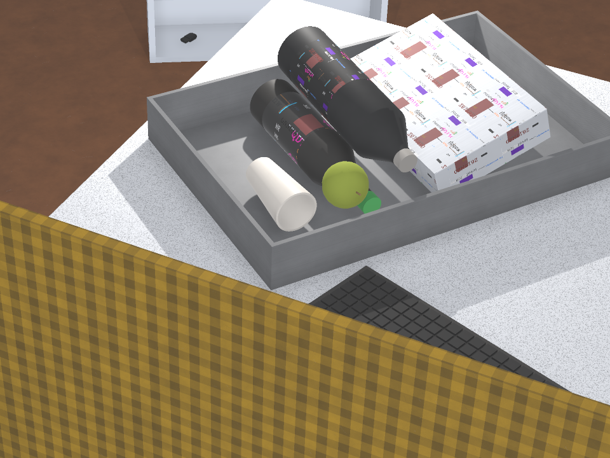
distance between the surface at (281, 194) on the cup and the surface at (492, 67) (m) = 0.4
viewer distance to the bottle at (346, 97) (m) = 2.1
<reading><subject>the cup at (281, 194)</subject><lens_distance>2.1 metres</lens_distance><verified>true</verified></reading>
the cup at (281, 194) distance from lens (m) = 2.1
